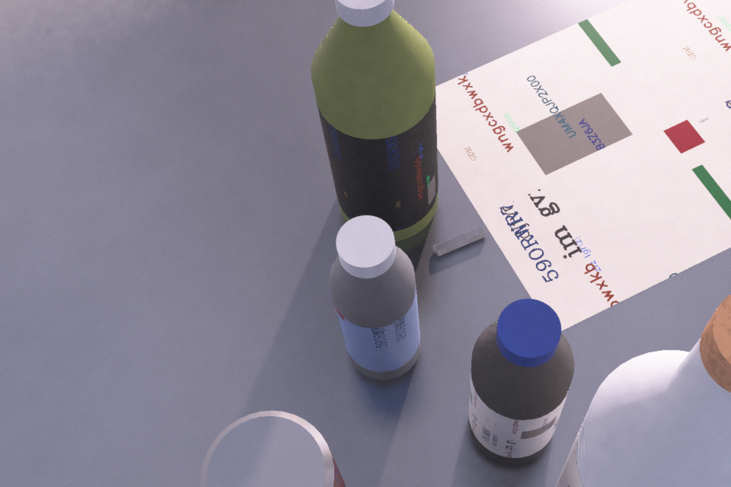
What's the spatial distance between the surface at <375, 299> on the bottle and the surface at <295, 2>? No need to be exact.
Around 34 cm.

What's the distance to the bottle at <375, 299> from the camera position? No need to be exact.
I'd say 50 cm.

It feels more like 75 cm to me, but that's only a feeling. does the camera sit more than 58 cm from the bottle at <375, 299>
Nope

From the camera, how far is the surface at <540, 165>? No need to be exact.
It's roughly 66 cm from the lens.

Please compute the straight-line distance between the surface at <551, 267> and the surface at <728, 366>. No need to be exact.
I'd say 35 cm.

